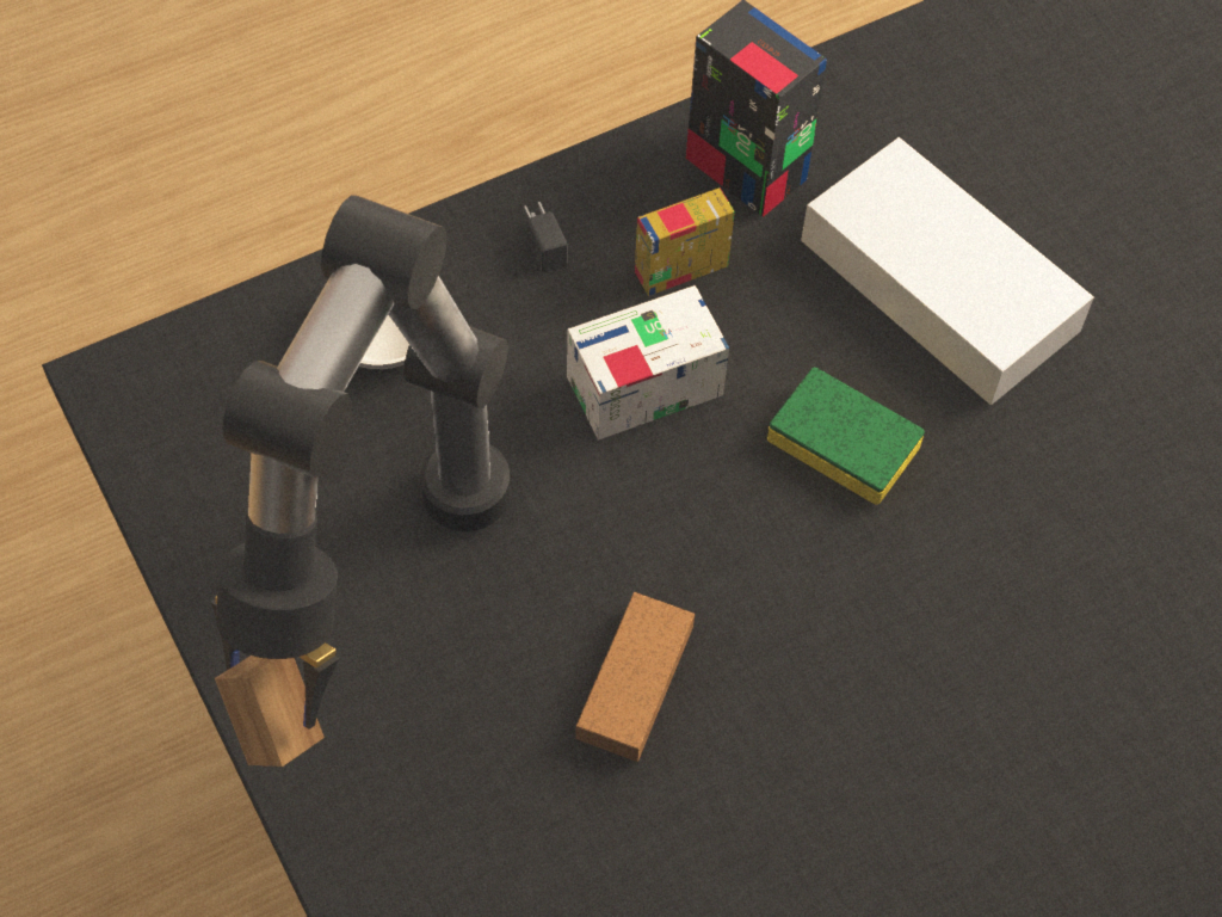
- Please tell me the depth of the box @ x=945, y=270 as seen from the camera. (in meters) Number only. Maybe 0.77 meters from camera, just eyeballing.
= 1.7
